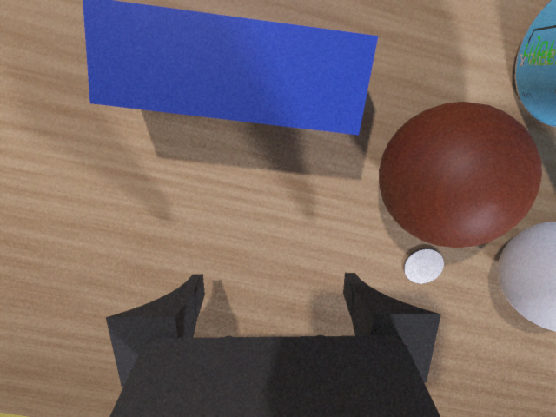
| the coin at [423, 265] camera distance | 21 cm |
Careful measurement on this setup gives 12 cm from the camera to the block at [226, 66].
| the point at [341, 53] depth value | 12 cm |
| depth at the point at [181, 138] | 17 cm |
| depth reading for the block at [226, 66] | 12 cm |
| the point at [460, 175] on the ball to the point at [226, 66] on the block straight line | 9 cm |
